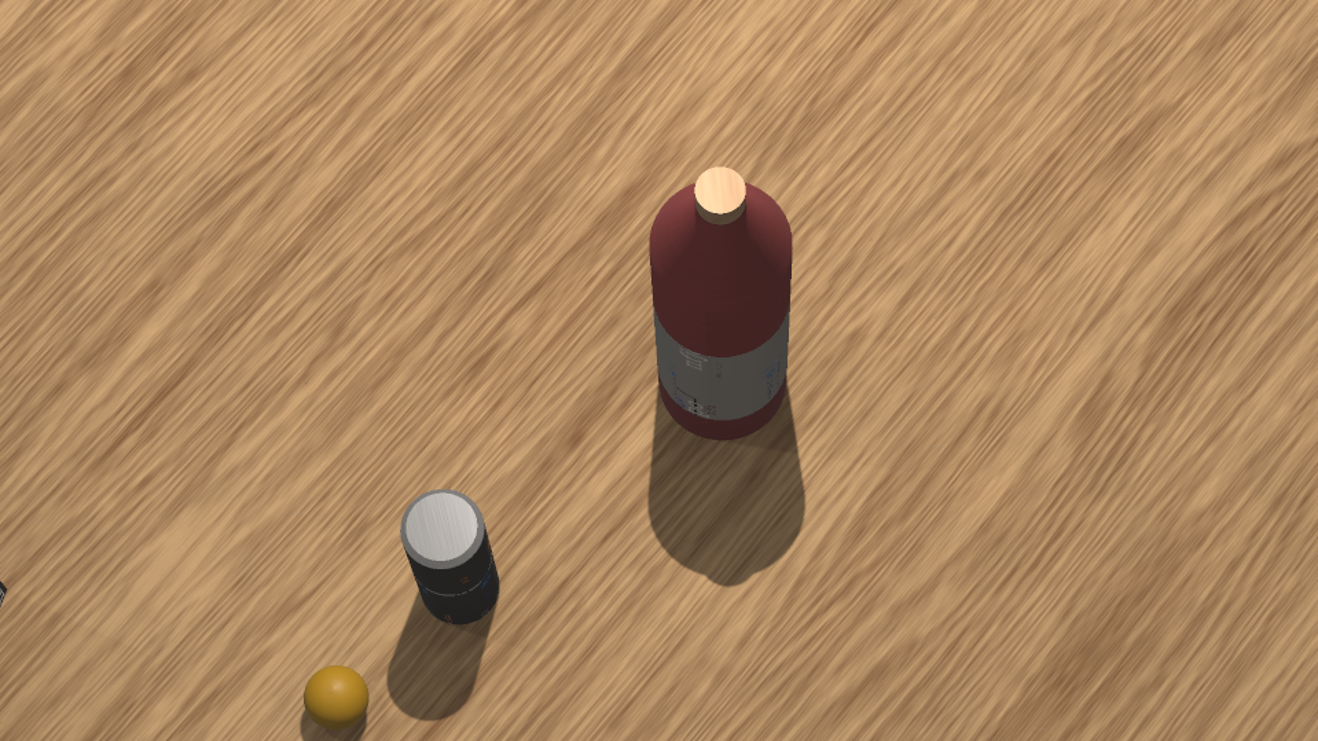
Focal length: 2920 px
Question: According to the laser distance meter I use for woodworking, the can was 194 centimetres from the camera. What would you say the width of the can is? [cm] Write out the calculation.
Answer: Distance ≈ 194.0 cm (your figure)
Opposite edges: (412, 569), (489, 543)
Size in pixels = √((489 − 412)² + (569 − 543)²) = 81 px
Physical size = distance × size in pixels / focal length = 194.0 × 81 / 2920 = 5.4 cm
